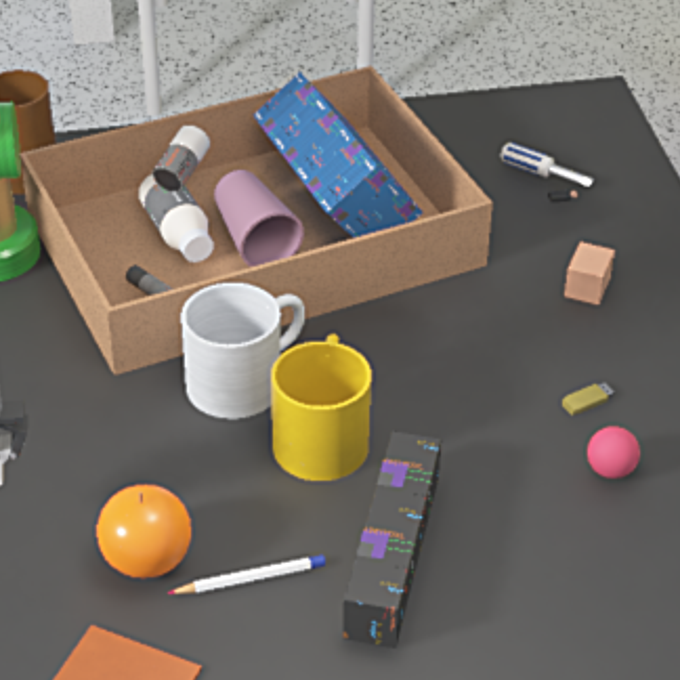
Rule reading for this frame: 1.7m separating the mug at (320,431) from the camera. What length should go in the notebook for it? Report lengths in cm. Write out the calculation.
Distance = 170.0 cm (from the question)
Endpoints: (321, 343), (321, 479)
Apparent span = 479 - 343 = 136 px
Focal length ≈ 1670 px
Real span = distance * apparent span / focal length = 170.0 * 136 / 1670 = 13.8 cm
